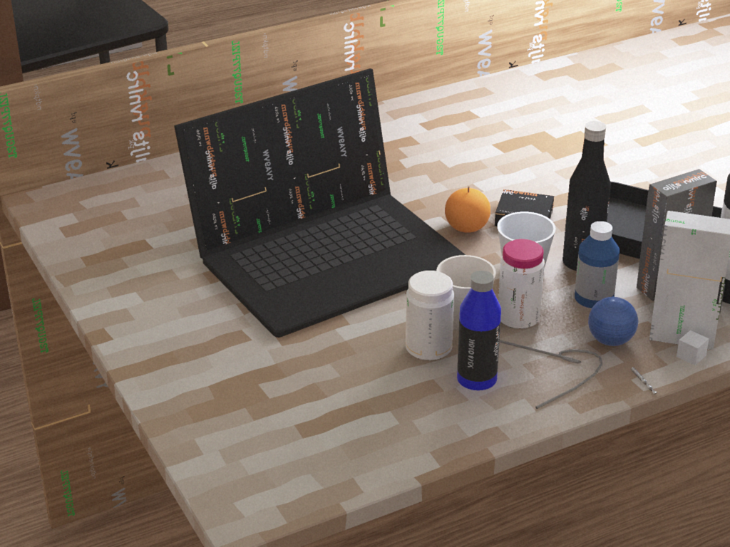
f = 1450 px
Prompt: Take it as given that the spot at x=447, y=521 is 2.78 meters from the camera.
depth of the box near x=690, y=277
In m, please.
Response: 1.95 meters

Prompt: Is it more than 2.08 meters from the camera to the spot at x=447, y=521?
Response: yep

